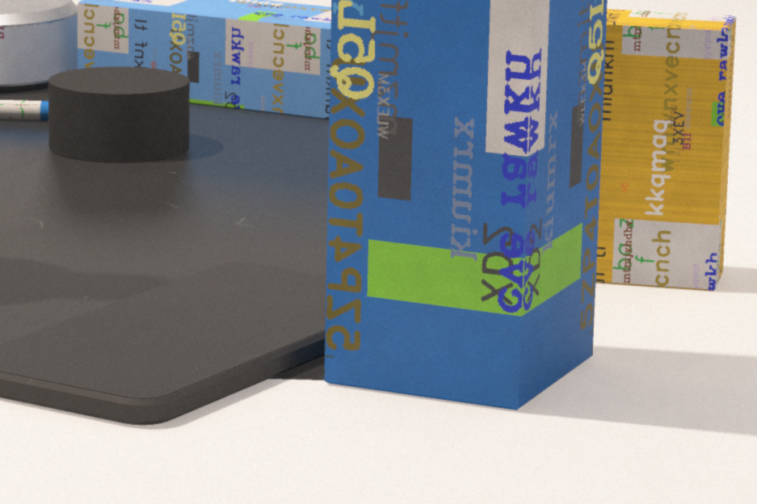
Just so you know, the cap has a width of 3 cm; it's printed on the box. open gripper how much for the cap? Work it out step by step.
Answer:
Physical size ~ 3.0 cm (from the question)
No estimate is needed, so the answer is 3.0 cm.
